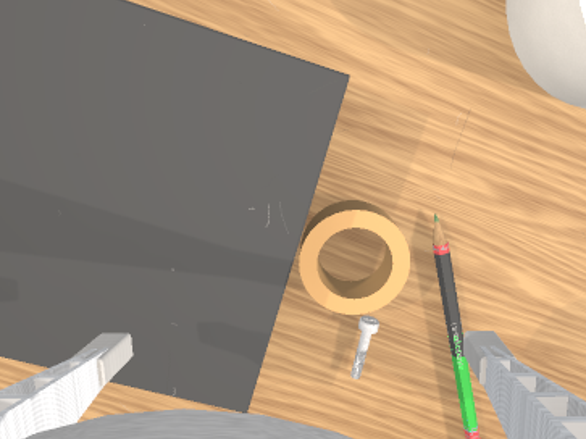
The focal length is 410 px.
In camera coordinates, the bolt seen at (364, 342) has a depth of 195 mm.
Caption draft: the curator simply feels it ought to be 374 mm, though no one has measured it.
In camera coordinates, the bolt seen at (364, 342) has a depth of 195 mm.
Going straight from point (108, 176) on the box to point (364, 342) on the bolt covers 130 mm.
